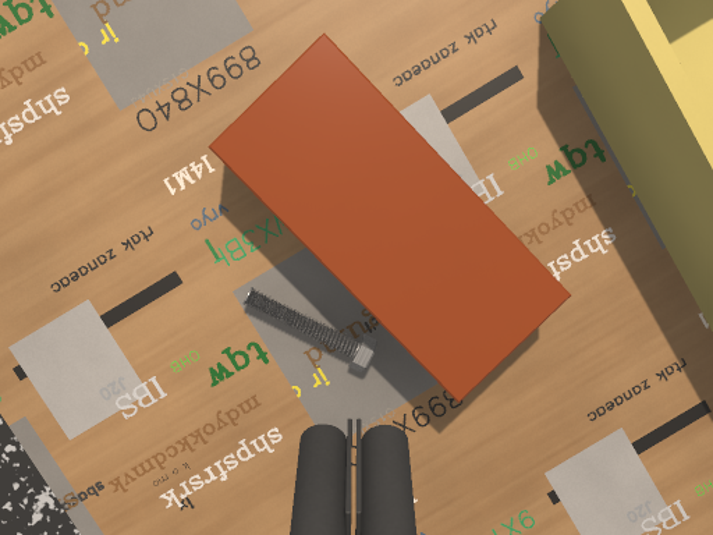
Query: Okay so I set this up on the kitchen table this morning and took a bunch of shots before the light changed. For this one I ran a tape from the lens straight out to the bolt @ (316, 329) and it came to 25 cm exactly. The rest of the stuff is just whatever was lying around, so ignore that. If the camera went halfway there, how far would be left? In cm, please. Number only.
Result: 12.5
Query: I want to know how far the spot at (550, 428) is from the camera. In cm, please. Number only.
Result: 26.4
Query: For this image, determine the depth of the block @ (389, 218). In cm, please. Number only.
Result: 22.1
